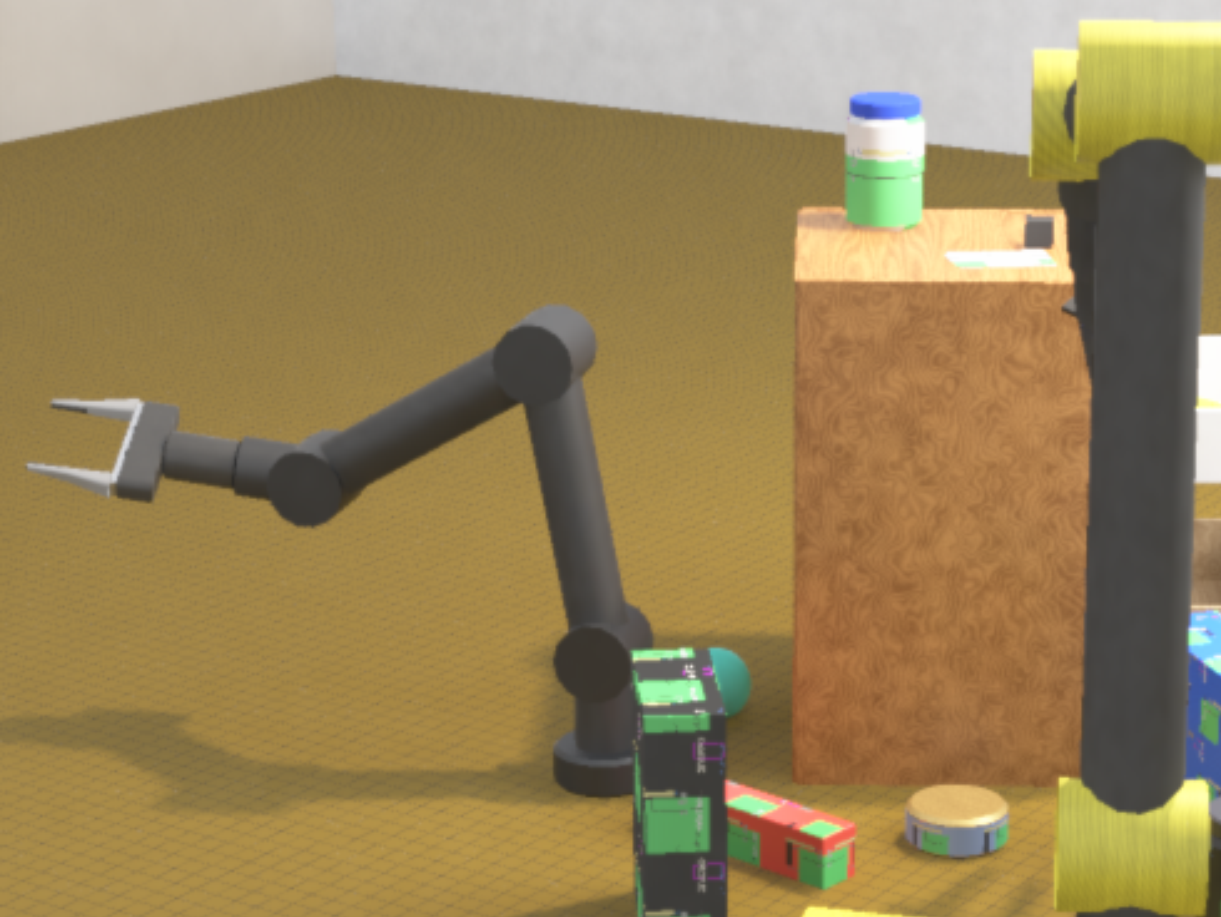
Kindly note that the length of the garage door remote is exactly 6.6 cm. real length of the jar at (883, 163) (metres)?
0.12 meters.
